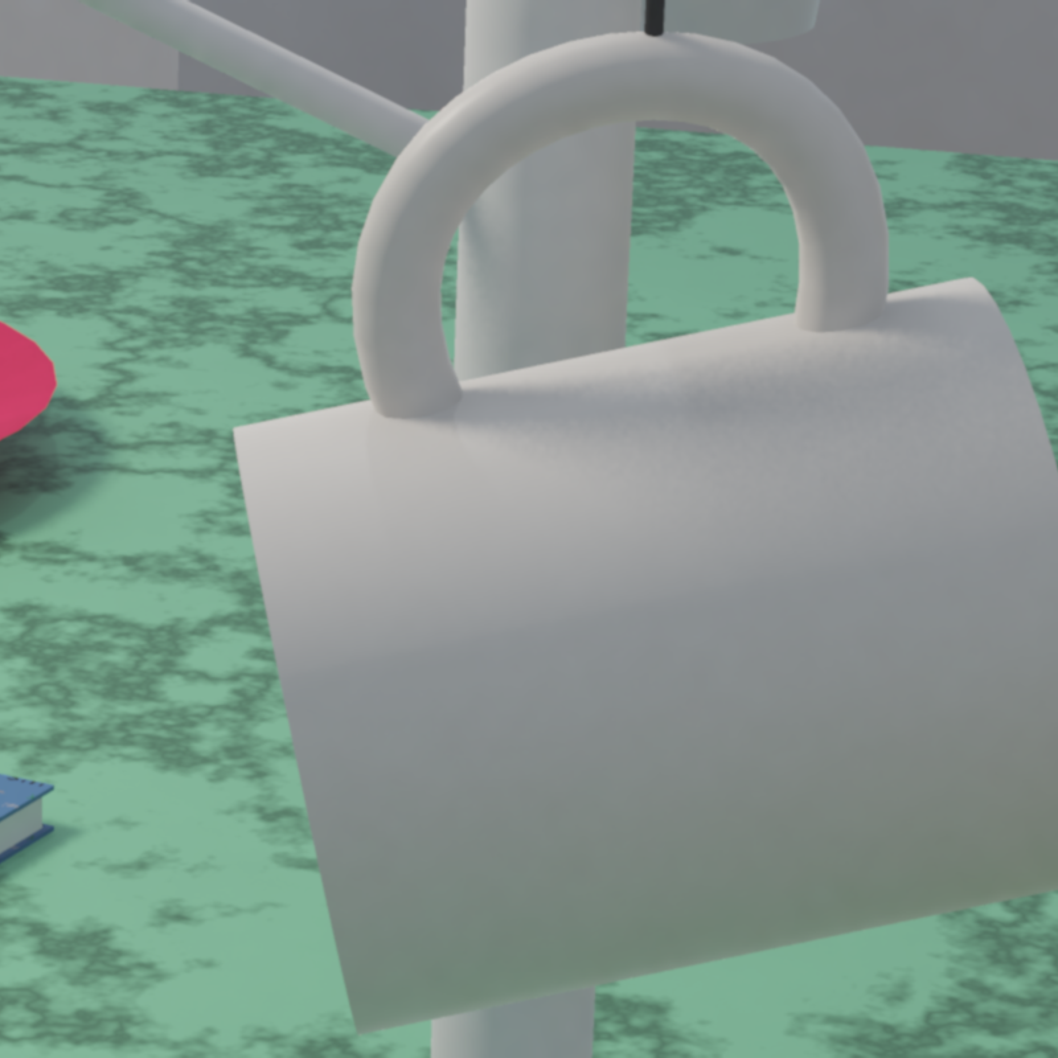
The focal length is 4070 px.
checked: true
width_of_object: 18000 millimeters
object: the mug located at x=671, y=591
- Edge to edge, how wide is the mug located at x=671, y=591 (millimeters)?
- That 18000 millimeters doesn't fit this picture. I'd estimate 86 millimeters.
